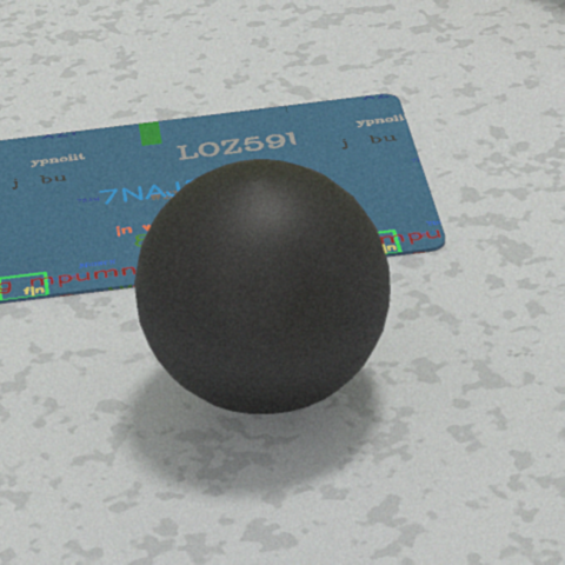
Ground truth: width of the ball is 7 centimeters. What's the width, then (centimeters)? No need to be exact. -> 7 centimeters
